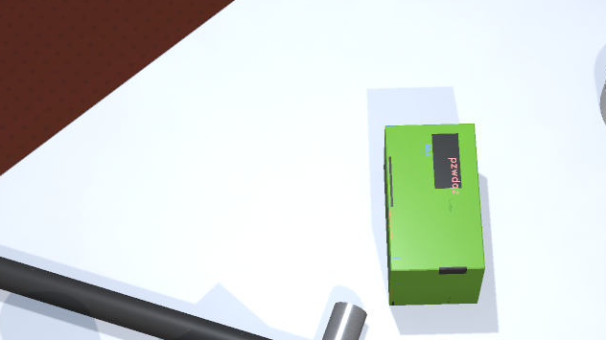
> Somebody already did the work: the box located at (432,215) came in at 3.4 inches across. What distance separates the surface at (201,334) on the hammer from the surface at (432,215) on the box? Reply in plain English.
It comes to 9.4 inches.
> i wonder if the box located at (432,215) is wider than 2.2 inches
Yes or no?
Yes
